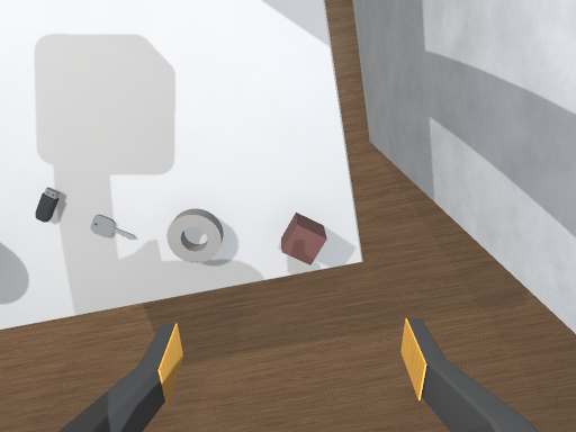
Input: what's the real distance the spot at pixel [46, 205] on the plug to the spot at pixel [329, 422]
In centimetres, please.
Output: Approx. 144.2 cm
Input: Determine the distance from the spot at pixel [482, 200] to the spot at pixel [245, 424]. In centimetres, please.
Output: Approx. 141.7 cm
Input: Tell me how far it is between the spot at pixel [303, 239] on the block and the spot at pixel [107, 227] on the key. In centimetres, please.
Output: Approx. 23.9 cm
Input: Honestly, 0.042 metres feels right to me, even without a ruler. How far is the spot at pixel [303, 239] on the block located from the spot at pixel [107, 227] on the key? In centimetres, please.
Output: Approx. 23.9 cm
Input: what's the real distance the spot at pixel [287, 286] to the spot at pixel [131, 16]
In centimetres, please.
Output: Approx. 101.5 cm
